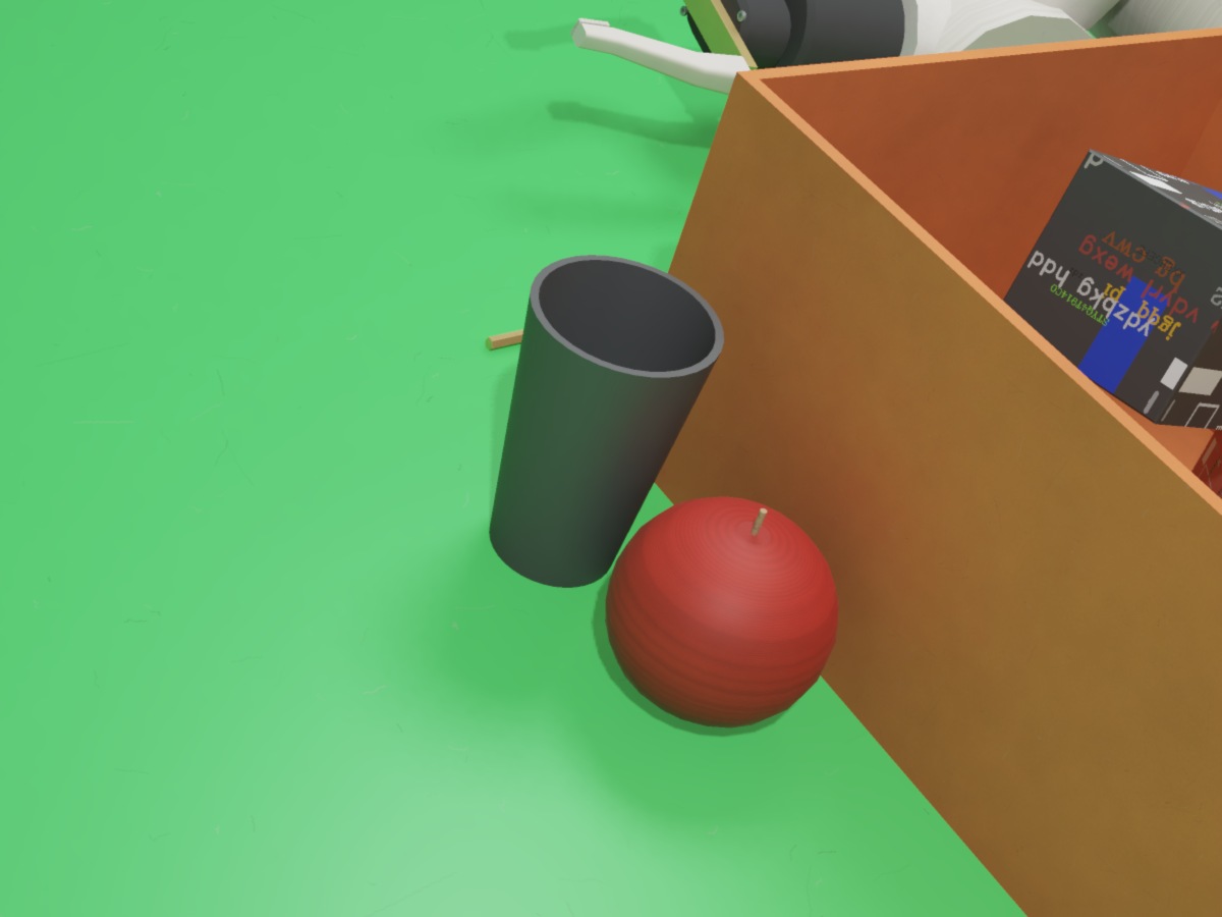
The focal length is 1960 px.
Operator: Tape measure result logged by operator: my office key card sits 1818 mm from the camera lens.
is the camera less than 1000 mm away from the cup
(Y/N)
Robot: Y
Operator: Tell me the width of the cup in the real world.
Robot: 59 mm
